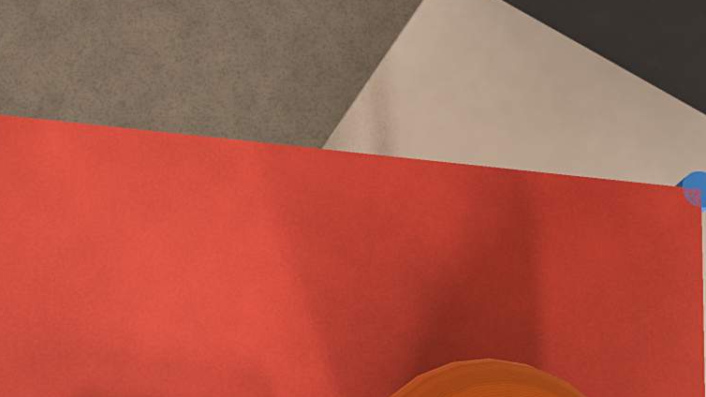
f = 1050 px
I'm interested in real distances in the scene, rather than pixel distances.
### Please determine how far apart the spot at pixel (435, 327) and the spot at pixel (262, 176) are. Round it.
6 cm

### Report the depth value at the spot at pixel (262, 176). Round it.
29 cm

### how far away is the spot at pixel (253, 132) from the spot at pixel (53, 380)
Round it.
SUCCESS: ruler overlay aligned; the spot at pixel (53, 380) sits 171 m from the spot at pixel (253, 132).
I think there's been a mix-up: it looks like 171 cm, not 171 m.

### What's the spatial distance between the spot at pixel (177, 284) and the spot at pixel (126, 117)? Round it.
173 cm

